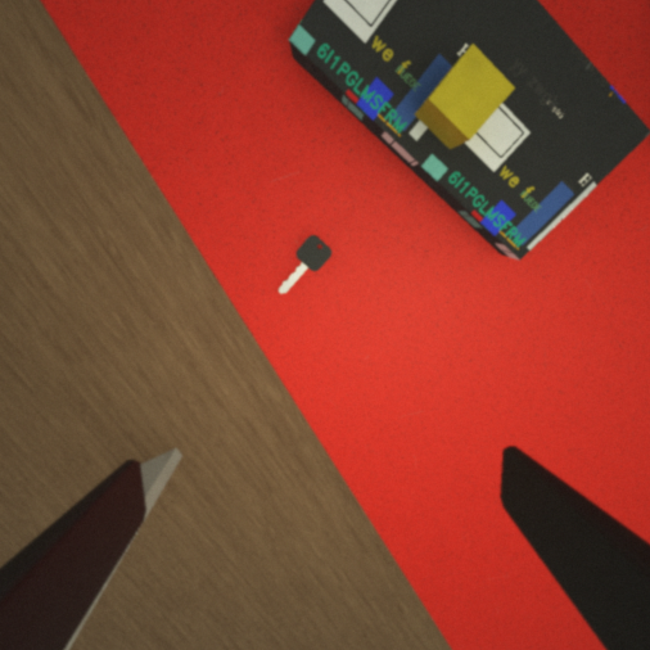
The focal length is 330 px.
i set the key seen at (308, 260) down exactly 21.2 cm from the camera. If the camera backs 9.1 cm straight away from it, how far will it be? 30.3 cm.
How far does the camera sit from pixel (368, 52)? Roughly 15.8 cm.
